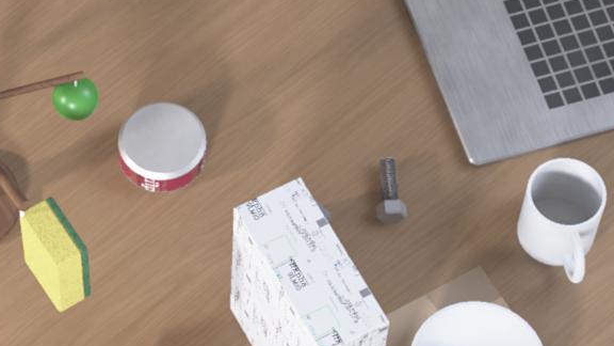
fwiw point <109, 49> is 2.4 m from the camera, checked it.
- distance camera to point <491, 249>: 2.3 m
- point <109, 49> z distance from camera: 2.4 m
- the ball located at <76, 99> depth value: 2.2 m
